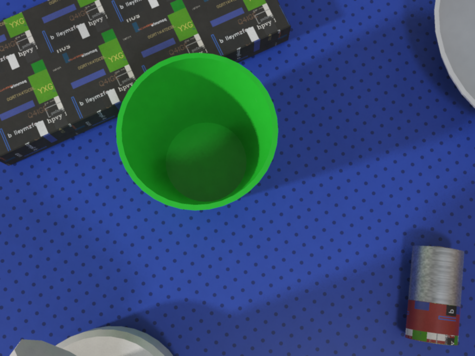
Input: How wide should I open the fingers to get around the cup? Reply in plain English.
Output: Maybe 3.5 inches.
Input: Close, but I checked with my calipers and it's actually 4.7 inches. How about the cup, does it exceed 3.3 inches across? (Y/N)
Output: Y
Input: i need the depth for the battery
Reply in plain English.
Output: 20.3 inches.
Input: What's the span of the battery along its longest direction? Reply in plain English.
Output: It's 3.2 inches long.
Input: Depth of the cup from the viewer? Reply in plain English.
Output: It's 22.7 inches away.
